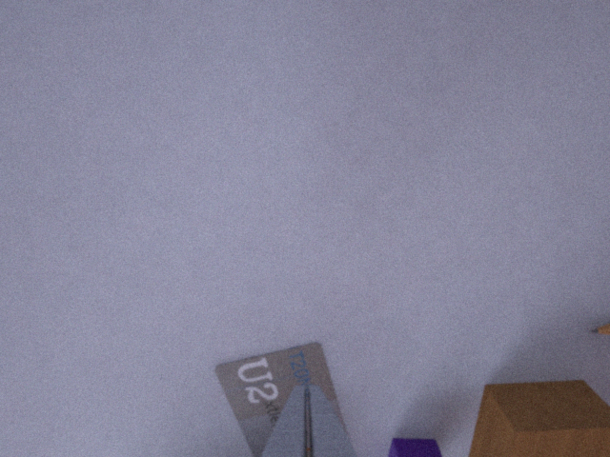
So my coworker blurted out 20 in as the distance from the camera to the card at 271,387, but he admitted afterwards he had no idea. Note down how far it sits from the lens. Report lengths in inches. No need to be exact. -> 7
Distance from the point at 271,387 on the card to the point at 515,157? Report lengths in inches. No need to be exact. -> 6
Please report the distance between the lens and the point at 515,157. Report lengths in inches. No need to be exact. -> 6
